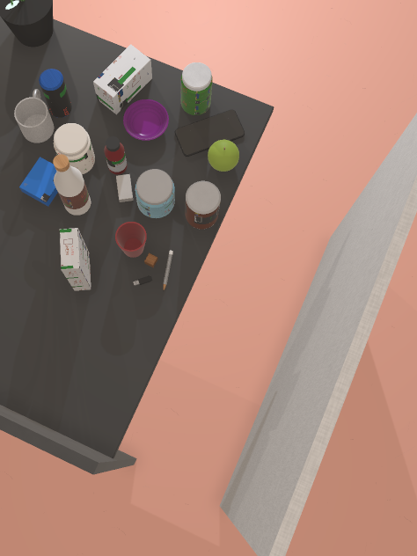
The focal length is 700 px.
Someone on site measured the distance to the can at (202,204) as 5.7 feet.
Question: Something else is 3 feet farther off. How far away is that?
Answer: 8.7 feet

